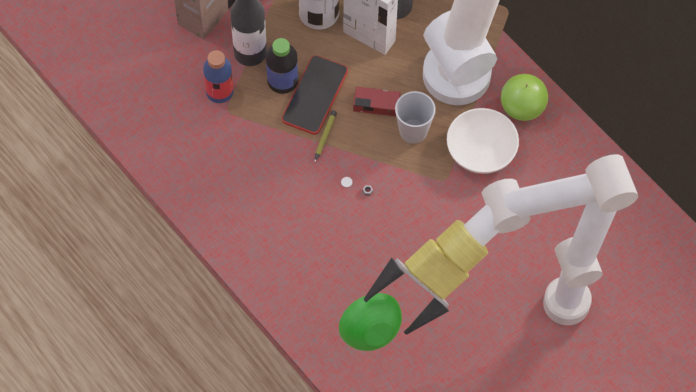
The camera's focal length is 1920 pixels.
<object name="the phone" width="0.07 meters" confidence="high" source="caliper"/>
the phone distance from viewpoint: 3.32 meters
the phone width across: 0.07 meters
